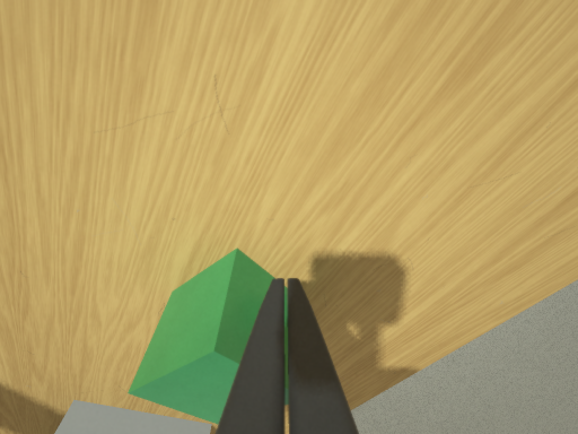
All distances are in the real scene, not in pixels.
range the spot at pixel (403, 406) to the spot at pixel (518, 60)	2381 millimeters
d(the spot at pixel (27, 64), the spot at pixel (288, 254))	120 millimeters
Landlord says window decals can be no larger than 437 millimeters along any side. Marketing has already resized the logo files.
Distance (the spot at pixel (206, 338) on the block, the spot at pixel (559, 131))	154 millimeters
